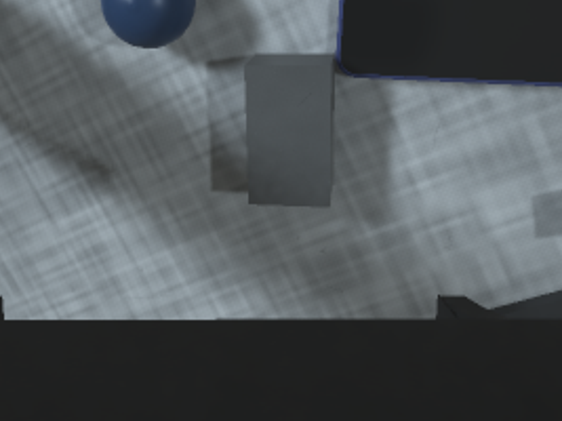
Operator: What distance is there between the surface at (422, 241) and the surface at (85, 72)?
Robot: approx. 19 cm
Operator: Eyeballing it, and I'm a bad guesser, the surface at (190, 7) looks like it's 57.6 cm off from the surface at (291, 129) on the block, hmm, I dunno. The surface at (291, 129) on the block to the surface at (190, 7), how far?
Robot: approx. 7 cm
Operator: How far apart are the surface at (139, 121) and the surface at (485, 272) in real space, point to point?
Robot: approx. 18.9 cm
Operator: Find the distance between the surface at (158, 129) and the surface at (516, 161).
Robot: approx. 17.3 cm
